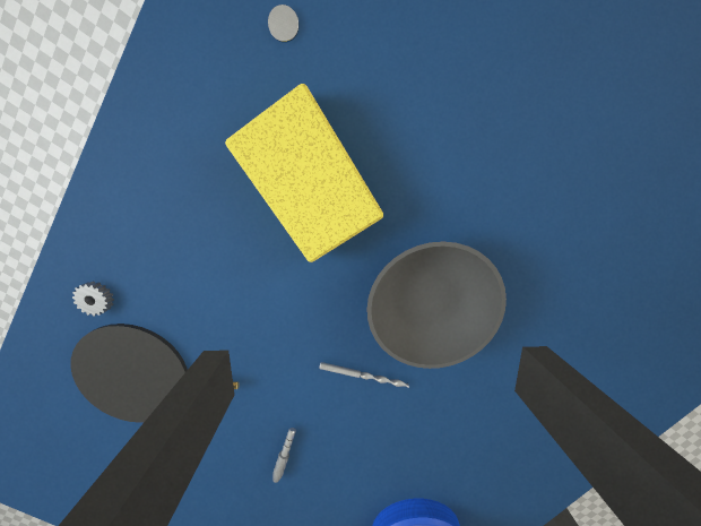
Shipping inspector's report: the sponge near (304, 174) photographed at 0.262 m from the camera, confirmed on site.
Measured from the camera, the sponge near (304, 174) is 0.262 m away.
